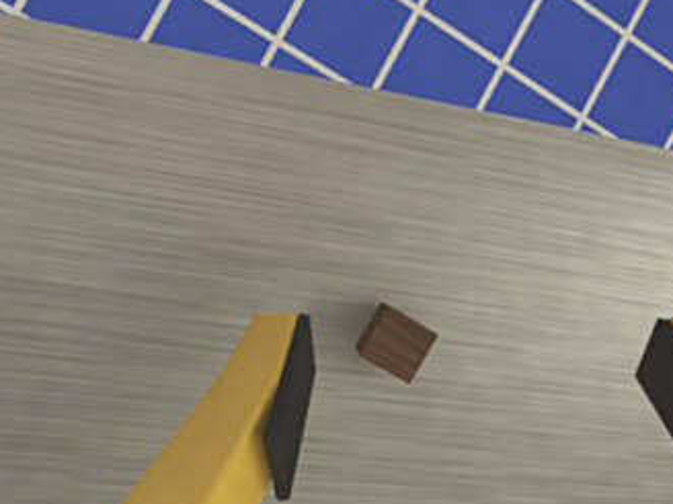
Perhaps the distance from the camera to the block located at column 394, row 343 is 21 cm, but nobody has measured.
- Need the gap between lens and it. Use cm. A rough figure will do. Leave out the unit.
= 17
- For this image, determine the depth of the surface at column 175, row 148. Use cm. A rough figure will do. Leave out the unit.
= 20
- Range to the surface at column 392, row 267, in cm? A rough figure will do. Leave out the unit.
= 20
